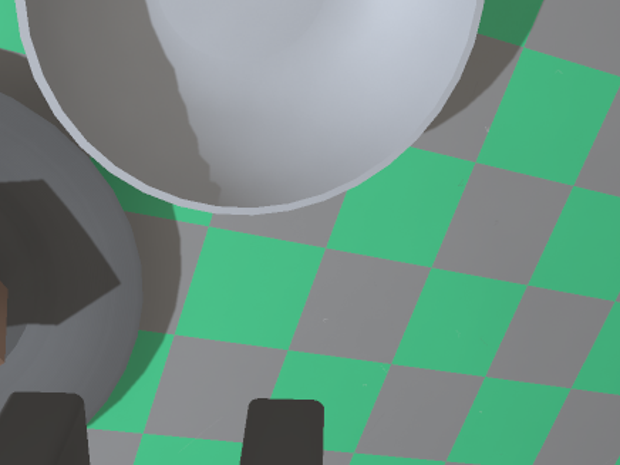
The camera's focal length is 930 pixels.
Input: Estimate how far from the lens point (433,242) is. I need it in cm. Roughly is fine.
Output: Maybe 42 centimetres.
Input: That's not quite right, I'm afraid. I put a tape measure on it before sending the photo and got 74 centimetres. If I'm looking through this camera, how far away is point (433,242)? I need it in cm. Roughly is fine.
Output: Depth: 74 centimetres.
